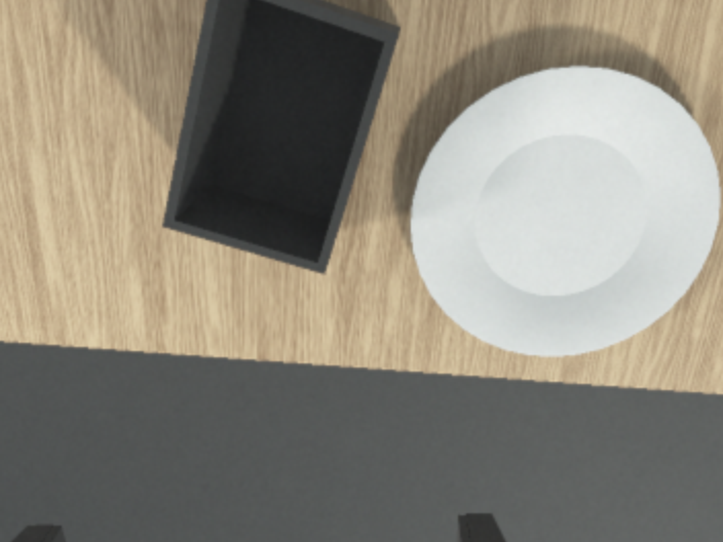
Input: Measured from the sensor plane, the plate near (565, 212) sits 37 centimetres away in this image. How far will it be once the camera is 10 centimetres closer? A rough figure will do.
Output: 27 centimetres
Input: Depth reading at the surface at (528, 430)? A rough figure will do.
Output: 109 centimetres
